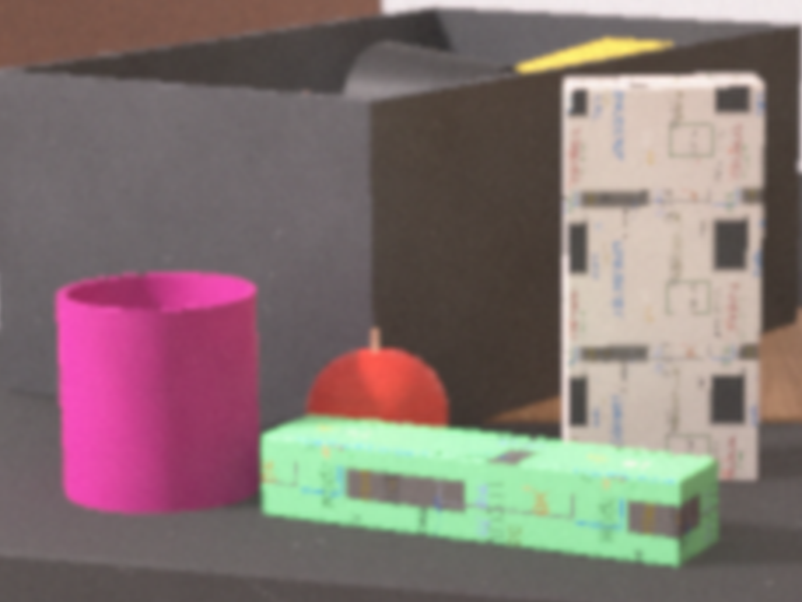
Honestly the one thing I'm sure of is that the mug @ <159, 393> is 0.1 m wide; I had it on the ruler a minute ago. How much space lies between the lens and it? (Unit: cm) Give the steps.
True span = 10.0 cm, as given
Edge pixels: (65, 397), (257, 389)
Span in the image = √((257 - 65)² + (397 - 389)²) = 192 px
Focal length ≈ 2930 px
Distance from the camera = focal length · true span / span in the image = 2930 · 10.0 / 192 = 152.6 cm
